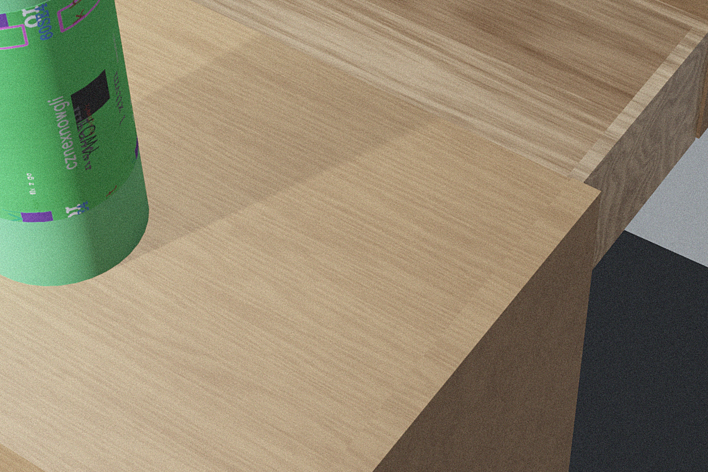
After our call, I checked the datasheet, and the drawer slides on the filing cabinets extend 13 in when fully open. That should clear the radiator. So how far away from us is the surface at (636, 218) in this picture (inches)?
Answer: 99 in.
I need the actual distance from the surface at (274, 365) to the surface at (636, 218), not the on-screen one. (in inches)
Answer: 73.1 in.
